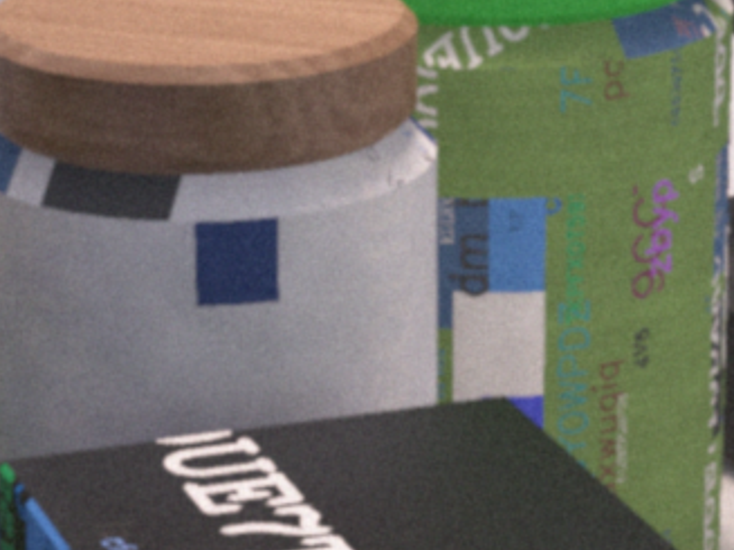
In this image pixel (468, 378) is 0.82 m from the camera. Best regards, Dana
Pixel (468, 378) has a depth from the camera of 0.82 m.
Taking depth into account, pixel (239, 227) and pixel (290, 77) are 0.03 m apart.
